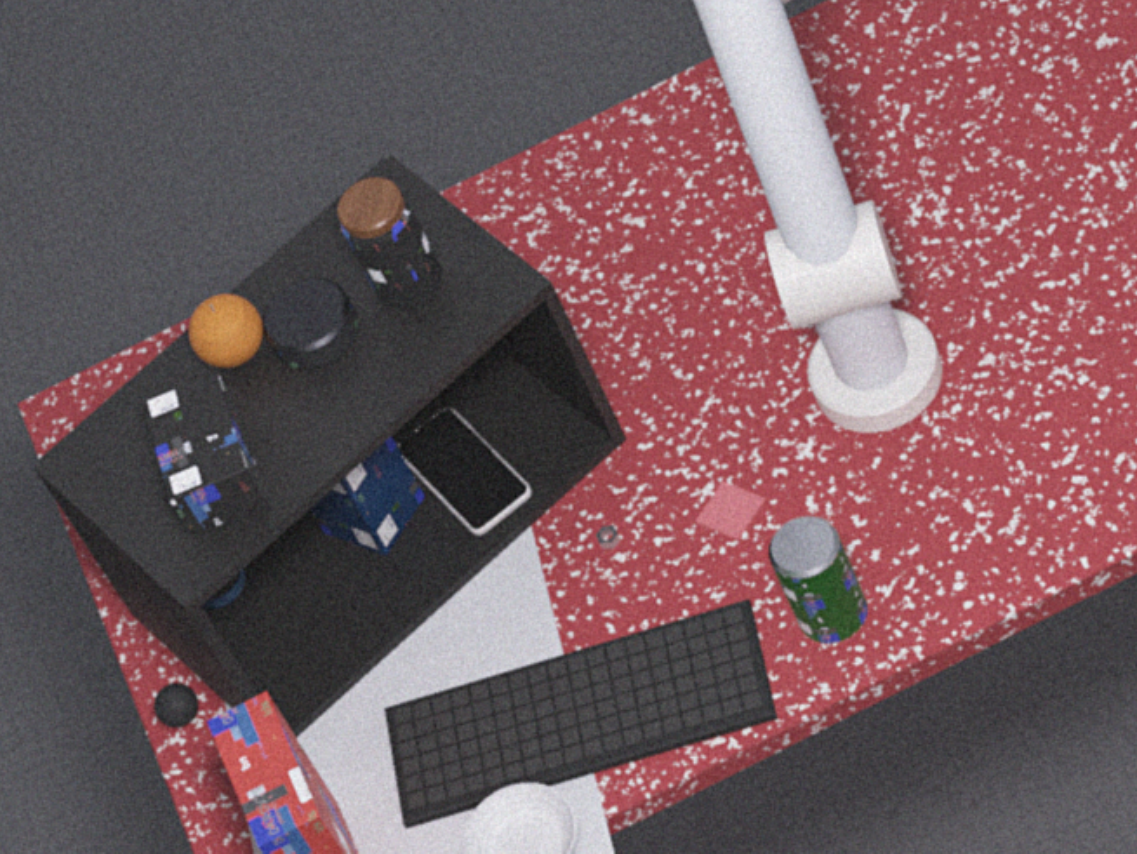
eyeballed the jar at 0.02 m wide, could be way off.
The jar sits 4.15 m from the camera.
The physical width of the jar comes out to 0.06 m.
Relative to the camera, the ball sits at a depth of 4.33 m.
